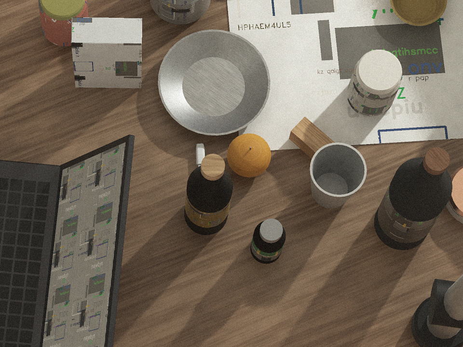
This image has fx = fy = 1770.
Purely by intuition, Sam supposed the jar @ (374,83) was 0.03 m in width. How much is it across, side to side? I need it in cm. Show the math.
Depth ≈ 239.5 cm
Edge pixels: (352, 75), (397, 91)
Apparent size = √((397 - 352)² + (91 - 75)²) = 48 px
Real size = depth × apparent size / focal length = 239.5 × 48 / 1770 = 6.5 cm
